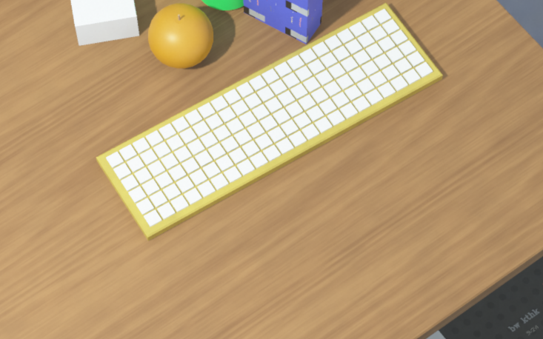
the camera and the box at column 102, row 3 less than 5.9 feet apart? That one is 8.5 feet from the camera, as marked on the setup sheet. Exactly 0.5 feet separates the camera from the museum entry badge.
No

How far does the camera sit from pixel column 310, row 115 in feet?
Around 8.3 feet

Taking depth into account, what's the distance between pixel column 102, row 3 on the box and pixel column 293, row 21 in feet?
Around 1 foot

